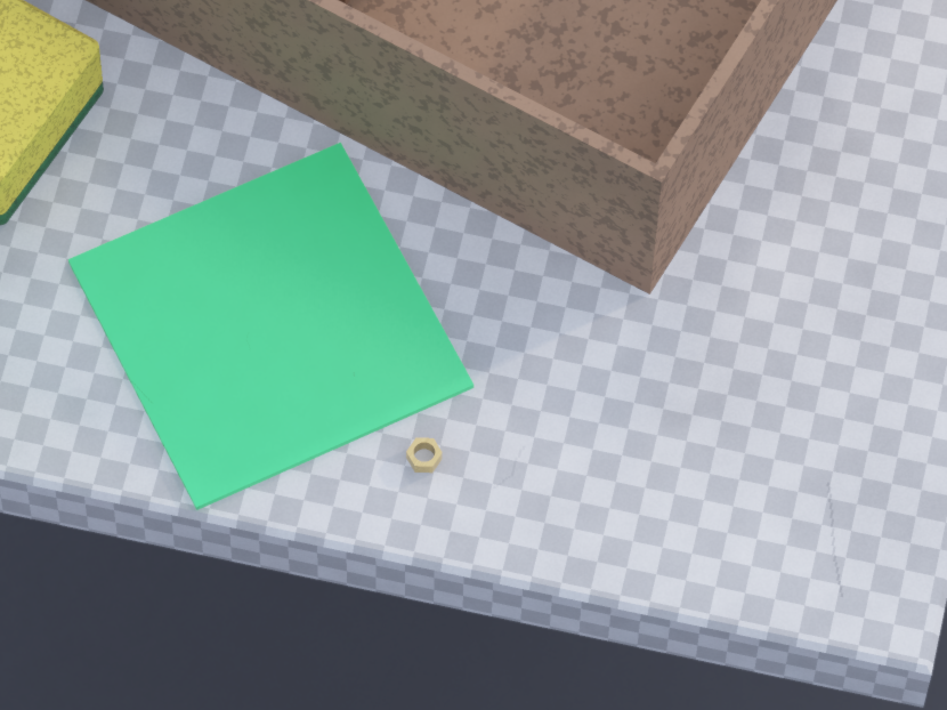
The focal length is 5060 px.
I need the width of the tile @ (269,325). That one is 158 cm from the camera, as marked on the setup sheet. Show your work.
Depth = 158.0 cm, as given
Edges: (132, 384), (407, 263)
Apparent size = √((407 − 132)² + (384 − 263)²) = 300 px
Actual size = depth × apparent size / focal length = 158.0 × 300 / 5060 = 9.4 cm
